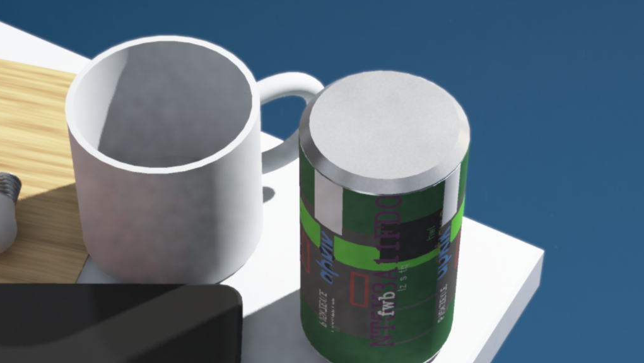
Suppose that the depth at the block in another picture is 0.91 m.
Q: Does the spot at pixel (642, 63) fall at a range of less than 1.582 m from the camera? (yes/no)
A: No.
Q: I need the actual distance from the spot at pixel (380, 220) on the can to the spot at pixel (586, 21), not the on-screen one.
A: 1.542 m.
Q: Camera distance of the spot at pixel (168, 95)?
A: 0.82 m.
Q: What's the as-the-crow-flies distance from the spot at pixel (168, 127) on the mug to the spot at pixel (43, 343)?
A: 0.122 m.
